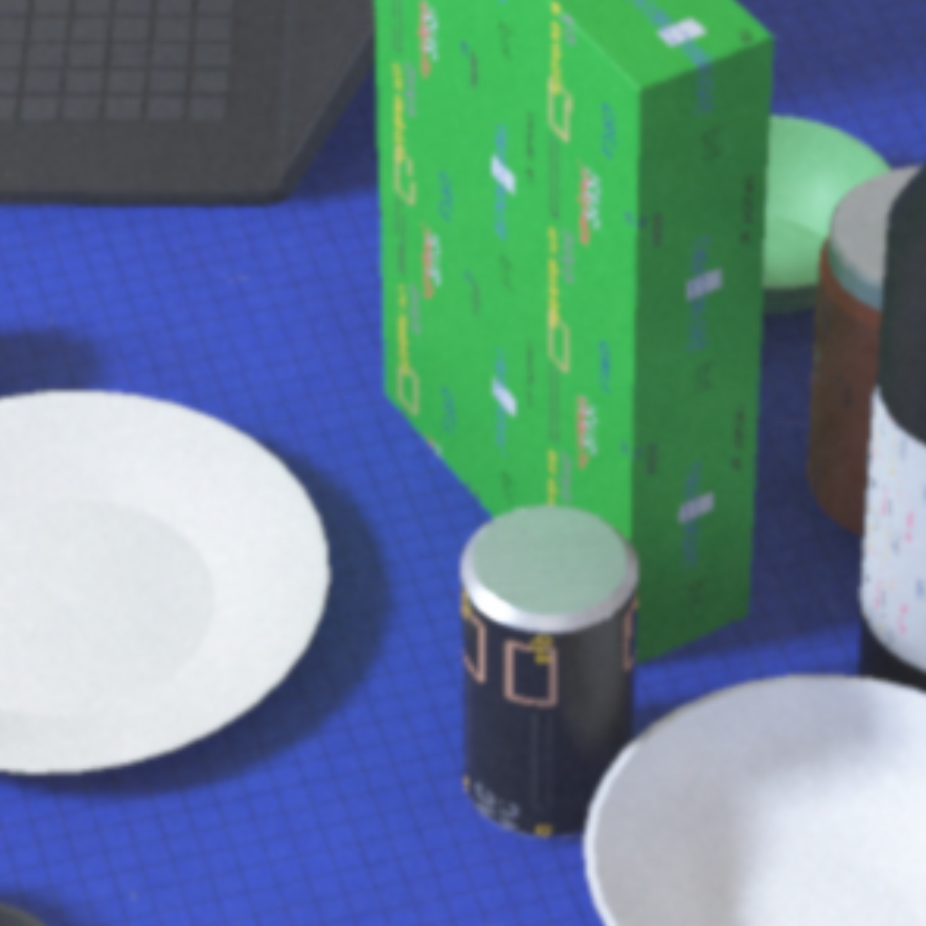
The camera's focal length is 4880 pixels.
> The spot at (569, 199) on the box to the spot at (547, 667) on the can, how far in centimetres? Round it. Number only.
18
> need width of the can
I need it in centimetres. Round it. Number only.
6
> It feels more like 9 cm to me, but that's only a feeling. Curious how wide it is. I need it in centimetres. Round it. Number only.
6
